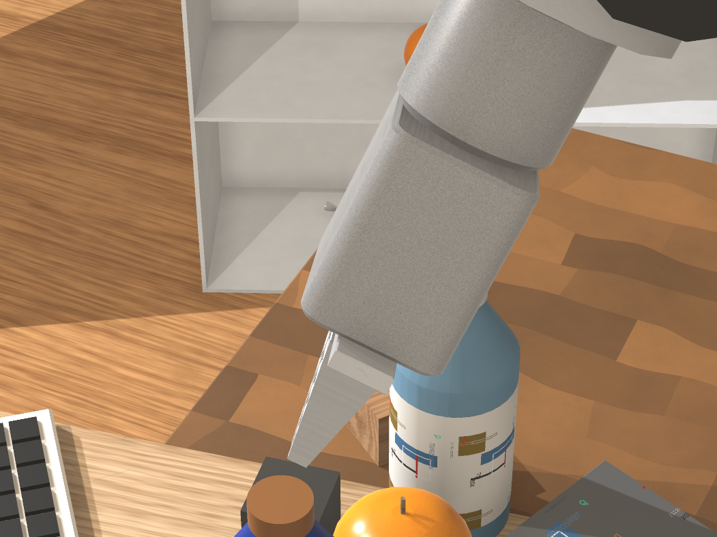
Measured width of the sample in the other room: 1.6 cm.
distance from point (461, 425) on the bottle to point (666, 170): 39 cm
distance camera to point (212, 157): 246 cm
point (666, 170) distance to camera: 124 cm
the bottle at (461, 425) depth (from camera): 92 cm
